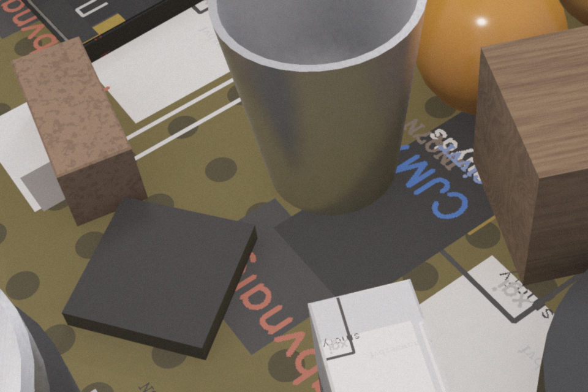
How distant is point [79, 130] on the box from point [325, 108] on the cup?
110 millimetres.
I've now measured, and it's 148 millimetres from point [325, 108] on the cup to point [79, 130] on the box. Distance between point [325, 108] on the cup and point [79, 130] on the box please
148 millimetres.
